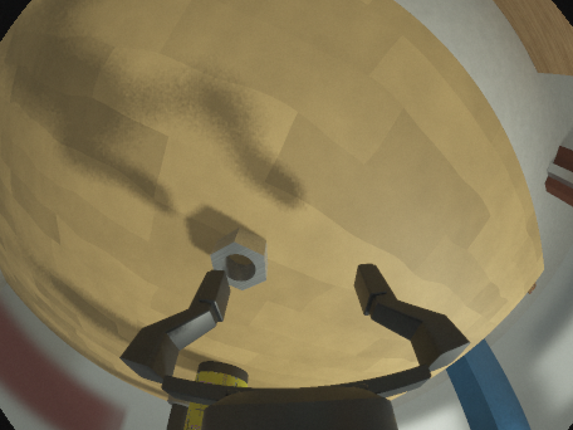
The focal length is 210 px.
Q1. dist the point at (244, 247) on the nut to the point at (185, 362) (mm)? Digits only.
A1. 231

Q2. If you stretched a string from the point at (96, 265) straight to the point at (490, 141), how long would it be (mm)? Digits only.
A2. 355

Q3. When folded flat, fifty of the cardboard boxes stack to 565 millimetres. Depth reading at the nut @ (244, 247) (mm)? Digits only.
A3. 115

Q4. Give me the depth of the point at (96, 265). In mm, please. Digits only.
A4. 146

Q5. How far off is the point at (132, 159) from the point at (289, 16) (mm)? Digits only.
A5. 123

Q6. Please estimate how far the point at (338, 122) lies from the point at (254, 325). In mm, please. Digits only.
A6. 169

